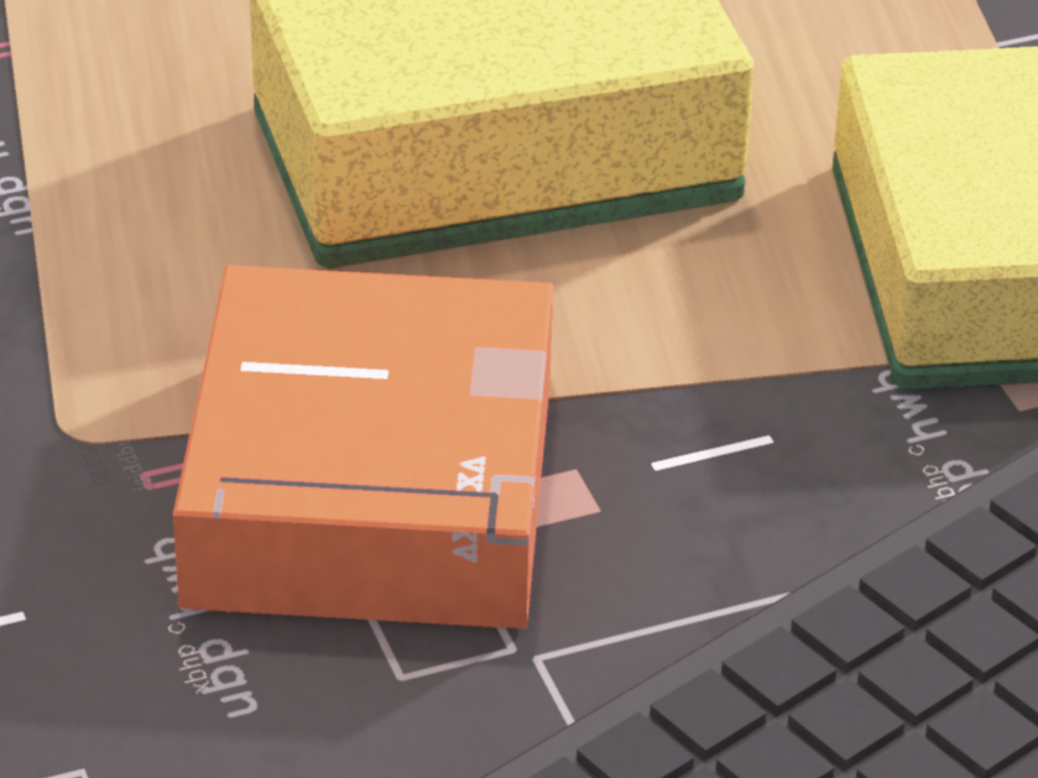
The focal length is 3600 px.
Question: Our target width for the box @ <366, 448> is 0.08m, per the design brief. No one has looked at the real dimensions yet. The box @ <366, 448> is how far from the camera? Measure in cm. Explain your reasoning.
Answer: Real size ≈ 7.3 cm
Edge pixels: (189, 435), (542, 456)
Size in pixels = √((542 - 189)² + (456 - 435)²) = 354 px
Depth = focal length · real size / size in pixels = 3600 · 7.3 / 354 = 74.2 cm
